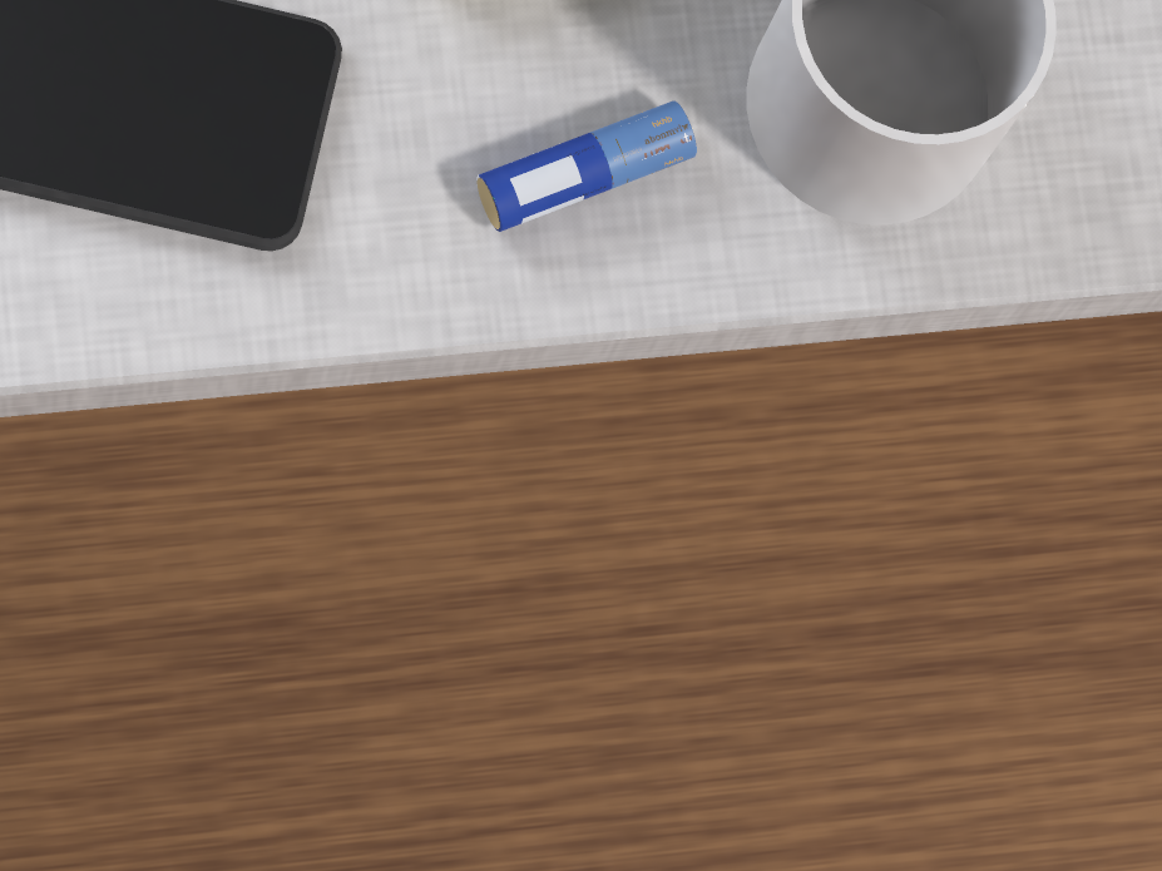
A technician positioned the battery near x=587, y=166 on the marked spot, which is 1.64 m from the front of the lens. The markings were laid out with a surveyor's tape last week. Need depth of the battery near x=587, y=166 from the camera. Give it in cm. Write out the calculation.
Distance from the camera ~ 164.0 cm (your figure)
Answer: 164.0 cm
